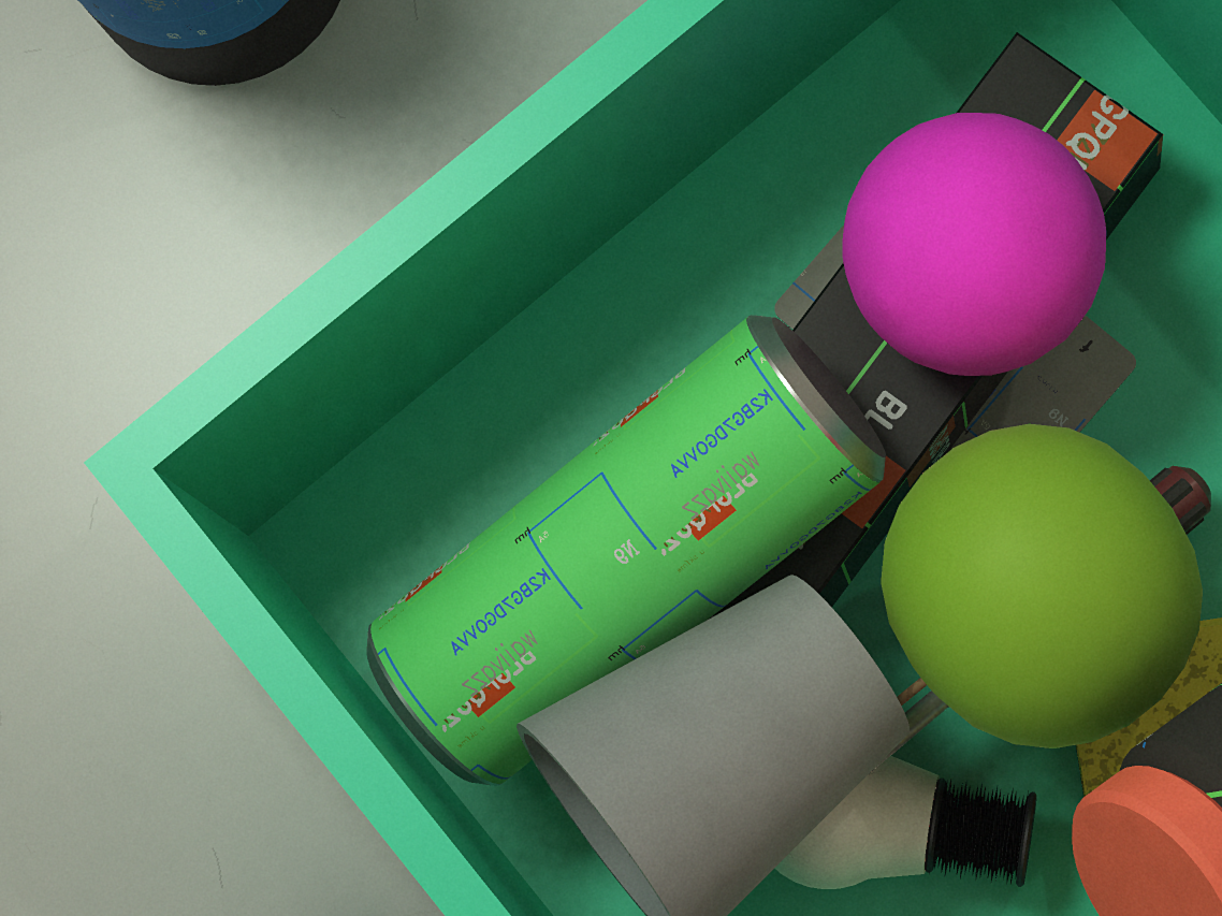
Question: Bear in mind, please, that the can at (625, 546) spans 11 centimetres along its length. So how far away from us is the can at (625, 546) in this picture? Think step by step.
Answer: Actual size ≈ 11.0 cm (given)
Edges: (405, 725), (836, 381)
Apparent size = √((836 − 405)² + (725 − 381)²) = 551 px
Focal length ≈ 4010 px
Depth = focal length × actual size / apparent size = 4010 × 11.0 / 551 = 80.1 cm
